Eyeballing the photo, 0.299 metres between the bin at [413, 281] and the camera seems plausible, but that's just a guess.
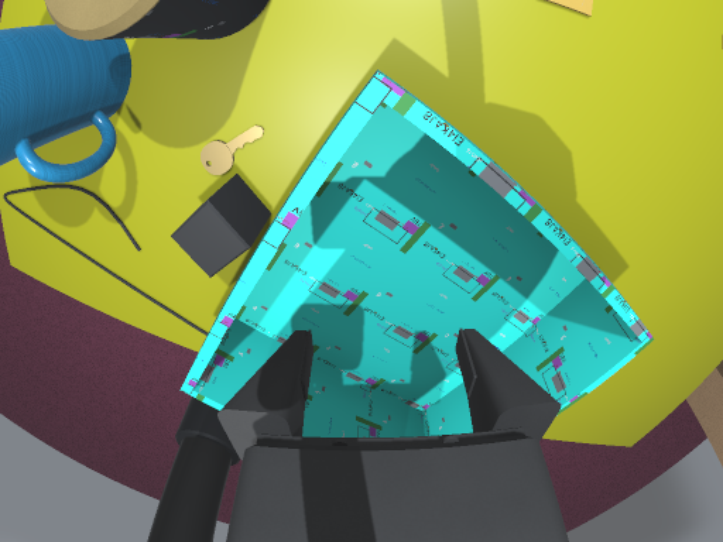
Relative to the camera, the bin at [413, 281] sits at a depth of 0.261 metres.
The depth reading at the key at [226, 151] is 0.213 metres.
